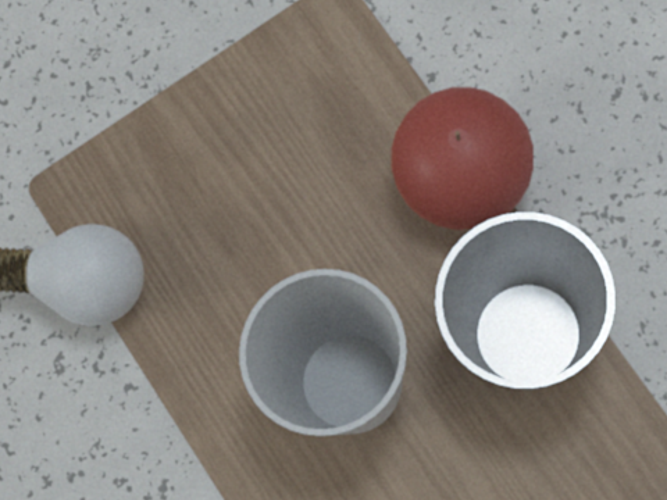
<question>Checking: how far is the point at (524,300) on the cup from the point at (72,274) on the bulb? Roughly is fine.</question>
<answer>Around 25 centimetres.</answer>
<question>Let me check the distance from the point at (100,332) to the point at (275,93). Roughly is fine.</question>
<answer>Approximately 17 centimetres.</answer>
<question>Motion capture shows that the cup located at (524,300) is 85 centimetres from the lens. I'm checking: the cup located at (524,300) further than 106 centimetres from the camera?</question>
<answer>no</answer>
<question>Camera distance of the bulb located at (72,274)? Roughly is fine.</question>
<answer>84 centimetres from the camera.</answer>
